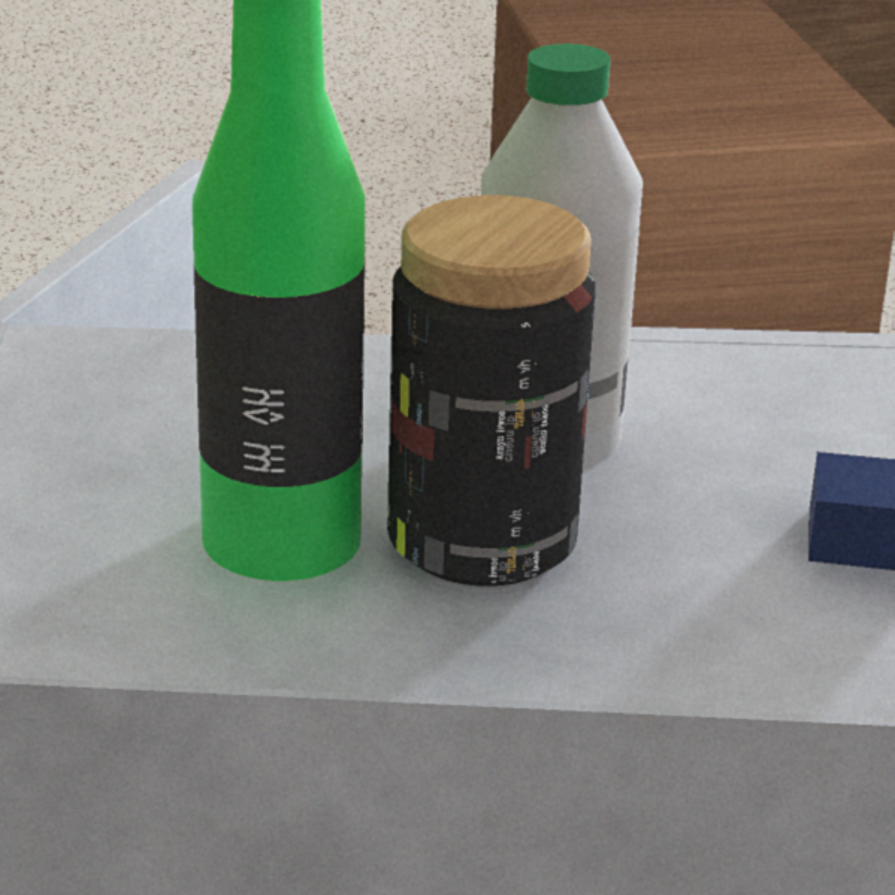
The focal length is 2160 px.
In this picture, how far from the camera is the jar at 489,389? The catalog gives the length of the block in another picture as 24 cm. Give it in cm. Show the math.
Physical size ≈ 13.8 cm
Opposite edges: (487, 586), (495, 196)
Size in the image = √((495 − 487)² + (586 − 196)²) = 390 px
Depth = focal length × physical size / size in the image = 2160 × 13.8 / 390 = 76.4 cm
